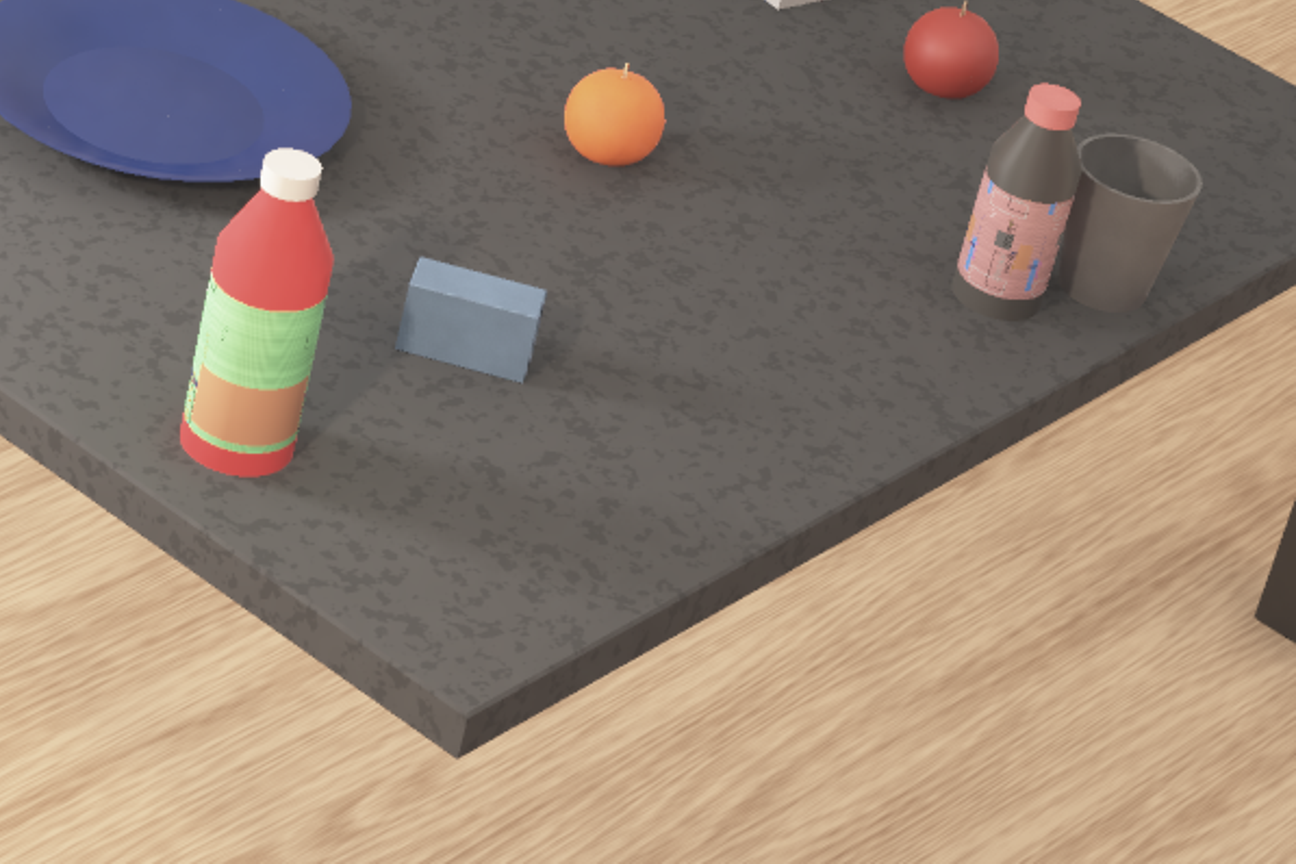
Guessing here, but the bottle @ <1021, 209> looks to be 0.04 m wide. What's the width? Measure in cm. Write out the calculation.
Distance ≈ 267.4 cm
Opposite edges: (979, 188), (1067, 214)
Apparent size = √((1067 − 979)² + (214 − 188)²) = 92 px
Focal length ≈ 4600 px
Actual size = distance × apparent size / focal length = 267.4 × 92 / 4600 = 5.3 cm
